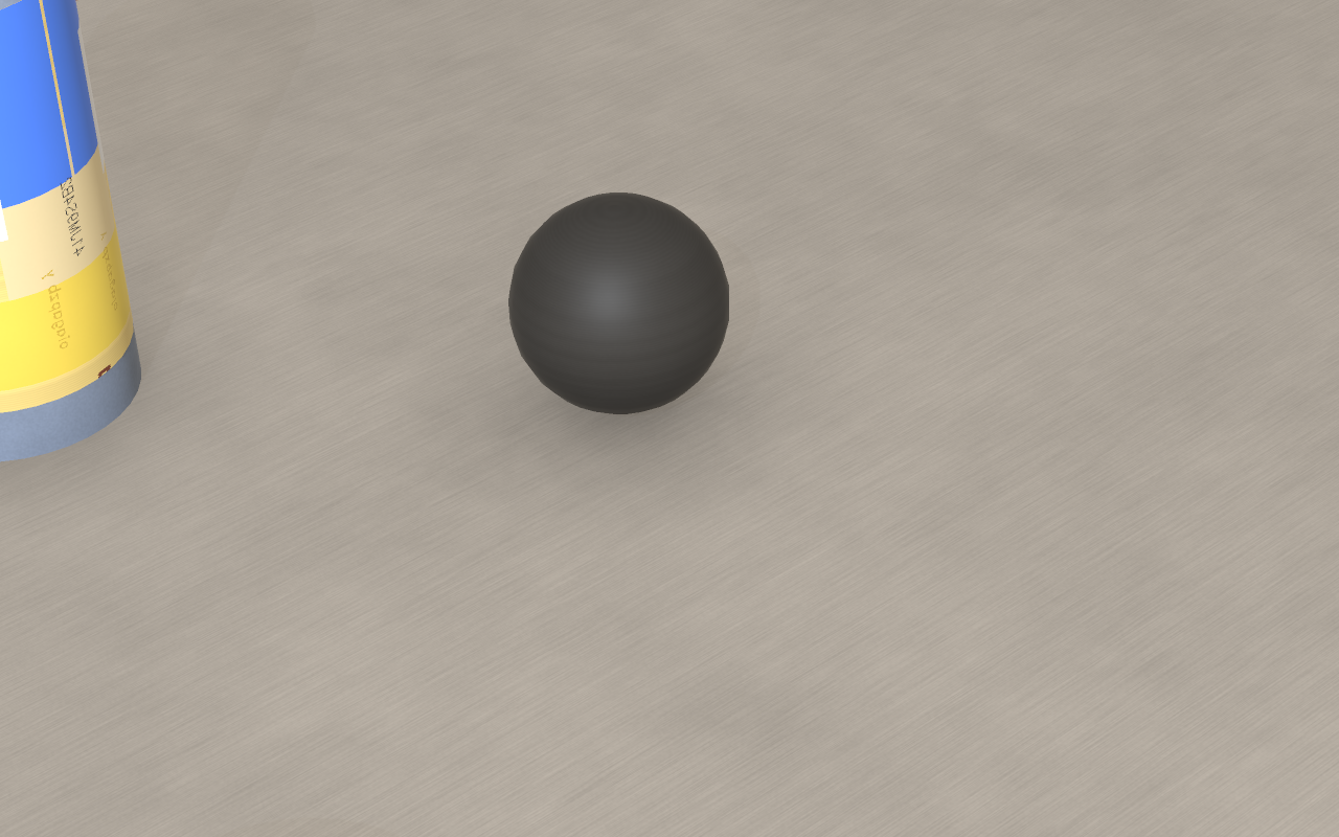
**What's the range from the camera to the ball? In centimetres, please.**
approx. 64.7 cm

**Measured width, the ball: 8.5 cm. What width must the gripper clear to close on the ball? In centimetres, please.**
8.5 cm

